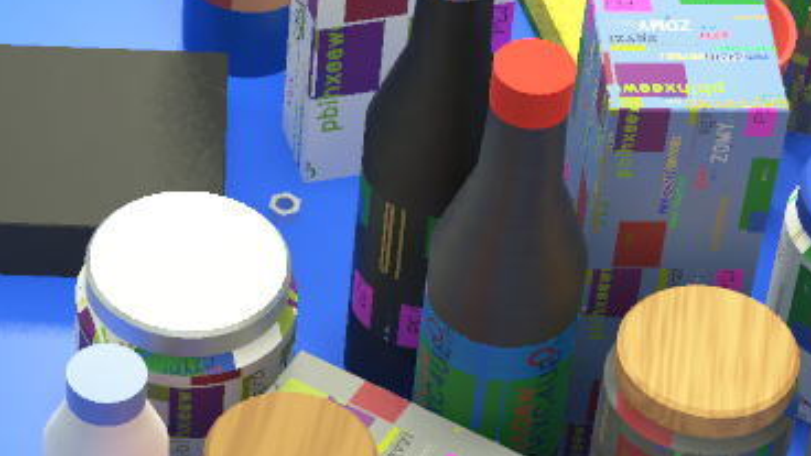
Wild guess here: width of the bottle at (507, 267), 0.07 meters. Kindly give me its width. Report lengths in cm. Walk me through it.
Distance from the camera ≈ 125.6 cm
Endpoints: (433, 237), (588, 261)
Size in pixels = √((588 - 433)² + (261 - 237)²) = 157 px
Focal length ≈ 3340 px
Physical size = distance from the camera · size in pixels / focal length = 125.6 · 157 / 3340 = 5.9 cm
